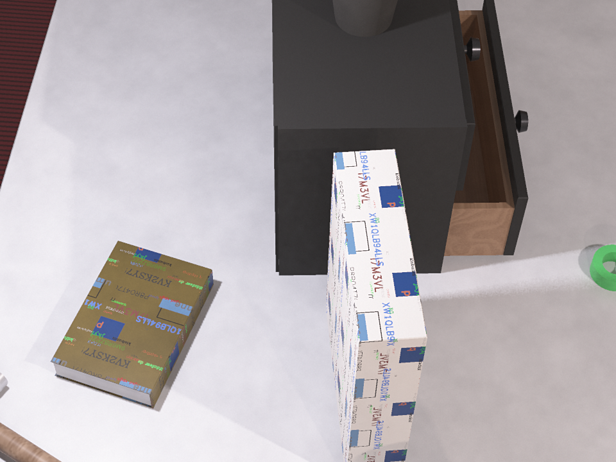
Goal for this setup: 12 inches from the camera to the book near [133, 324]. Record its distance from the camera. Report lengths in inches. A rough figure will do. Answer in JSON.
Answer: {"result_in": 53}
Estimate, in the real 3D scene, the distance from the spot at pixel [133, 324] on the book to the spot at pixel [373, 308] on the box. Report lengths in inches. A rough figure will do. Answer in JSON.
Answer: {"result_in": 15}
